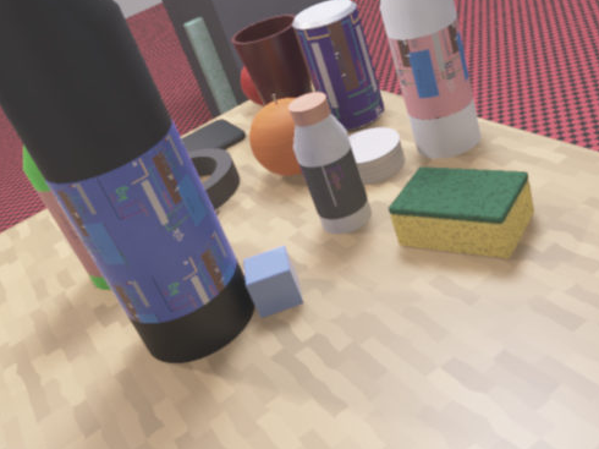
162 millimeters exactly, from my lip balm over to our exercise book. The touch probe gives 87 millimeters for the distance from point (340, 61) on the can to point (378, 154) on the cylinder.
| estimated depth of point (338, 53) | 473 millimeters |
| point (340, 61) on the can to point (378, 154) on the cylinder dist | 87 millimeters |
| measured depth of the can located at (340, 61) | 477 millimeters |
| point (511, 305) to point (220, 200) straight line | 234 millimeters |
